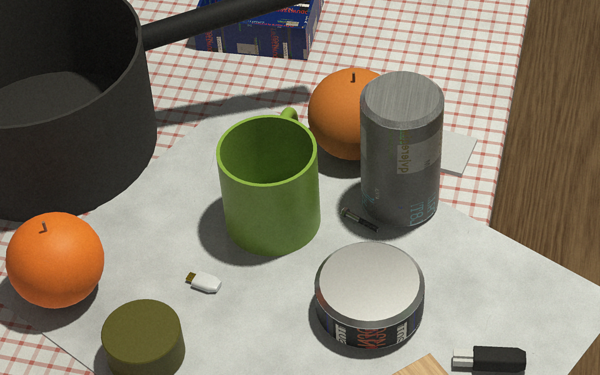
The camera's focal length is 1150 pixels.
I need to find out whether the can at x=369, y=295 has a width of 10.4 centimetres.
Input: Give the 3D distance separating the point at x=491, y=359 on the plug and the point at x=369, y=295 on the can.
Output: About 10.2 centimetres
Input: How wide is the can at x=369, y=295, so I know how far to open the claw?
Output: About 8.3 centimetres
